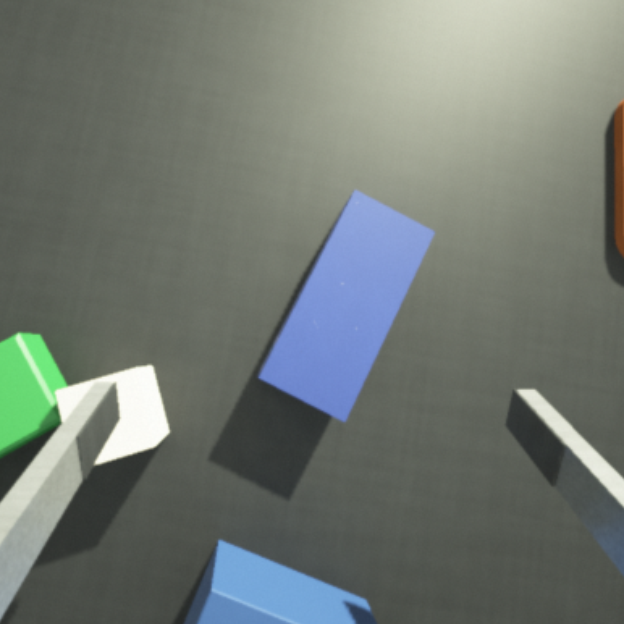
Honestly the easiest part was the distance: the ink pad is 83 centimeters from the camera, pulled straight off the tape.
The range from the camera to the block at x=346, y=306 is 16 centimeters.
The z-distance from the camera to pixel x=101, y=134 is 17 centimeters.
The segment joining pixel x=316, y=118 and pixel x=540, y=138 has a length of 10 centimeters.
